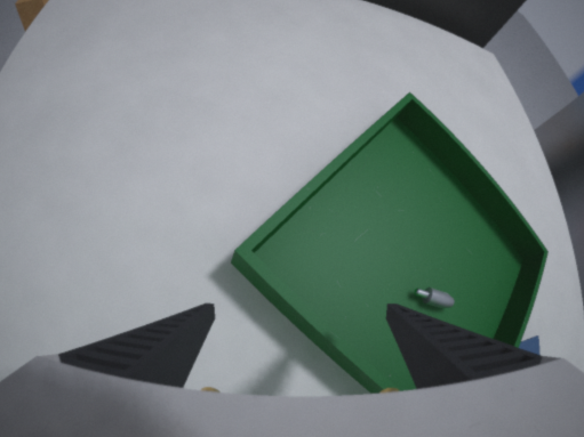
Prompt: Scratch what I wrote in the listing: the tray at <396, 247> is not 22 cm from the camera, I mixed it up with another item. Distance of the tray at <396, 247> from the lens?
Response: It's 22.1 cm away.

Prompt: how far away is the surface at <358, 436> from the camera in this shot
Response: 3.6 cm from the camera.

